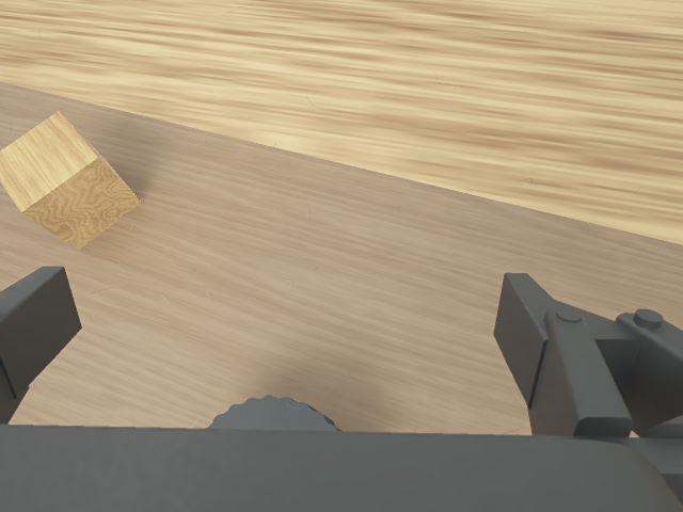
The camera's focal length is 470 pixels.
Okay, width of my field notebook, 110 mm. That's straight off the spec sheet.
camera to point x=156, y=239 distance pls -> 220 mm
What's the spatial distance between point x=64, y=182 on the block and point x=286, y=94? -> 118 mm
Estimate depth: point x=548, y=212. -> 206 mm
